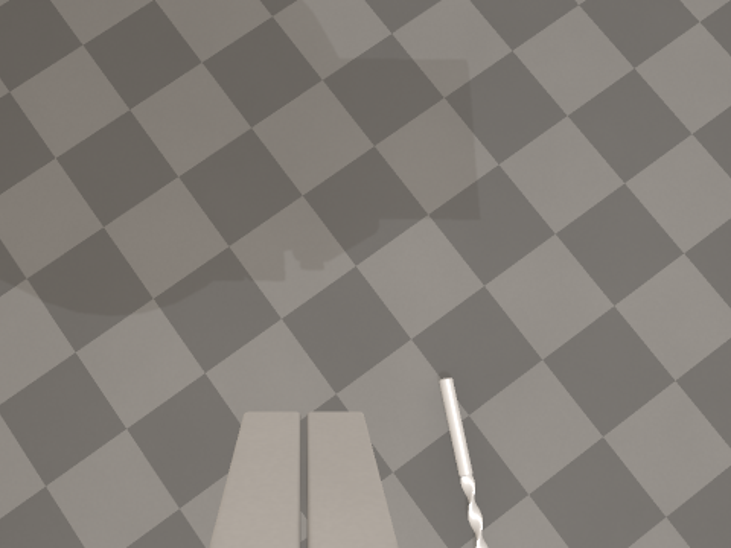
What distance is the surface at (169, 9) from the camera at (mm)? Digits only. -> 229
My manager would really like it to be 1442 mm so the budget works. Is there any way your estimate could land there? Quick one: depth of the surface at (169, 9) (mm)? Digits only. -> 229
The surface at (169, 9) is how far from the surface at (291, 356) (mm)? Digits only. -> 99
